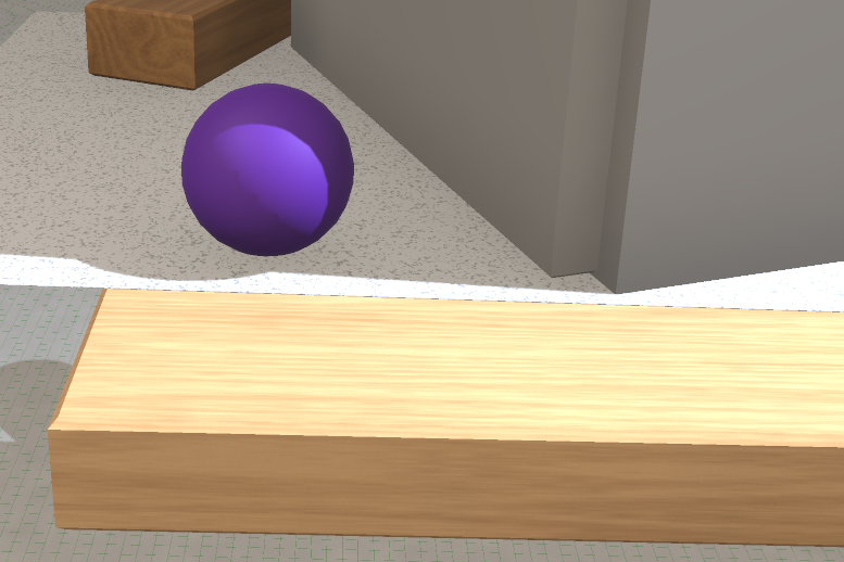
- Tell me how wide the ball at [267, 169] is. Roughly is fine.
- It's about 5 cm across.
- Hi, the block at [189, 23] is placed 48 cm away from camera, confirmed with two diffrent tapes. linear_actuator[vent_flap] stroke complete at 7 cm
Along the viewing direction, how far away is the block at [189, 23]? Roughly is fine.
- 48 cm from the camera.
